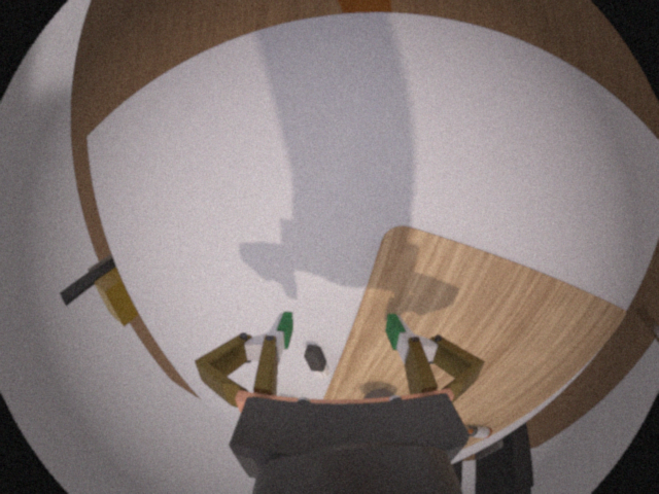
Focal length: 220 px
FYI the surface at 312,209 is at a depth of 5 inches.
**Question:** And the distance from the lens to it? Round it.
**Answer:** 5 inches.

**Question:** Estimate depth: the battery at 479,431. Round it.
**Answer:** 7 inches.

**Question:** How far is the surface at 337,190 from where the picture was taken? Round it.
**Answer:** 5 inches.

